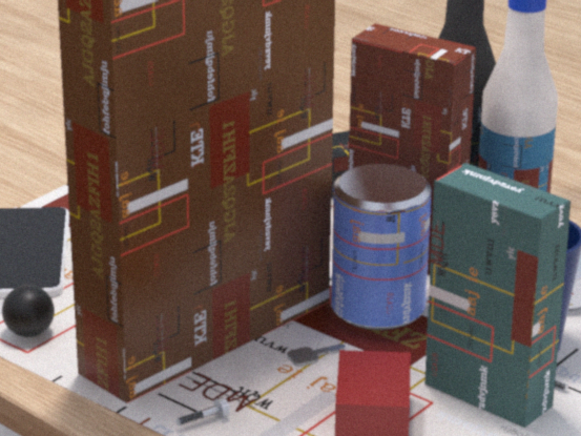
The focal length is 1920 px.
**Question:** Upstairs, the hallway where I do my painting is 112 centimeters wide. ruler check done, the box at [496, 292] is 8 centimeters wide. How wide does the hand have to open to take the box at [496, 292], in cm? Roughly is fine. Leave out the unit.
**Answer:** 8

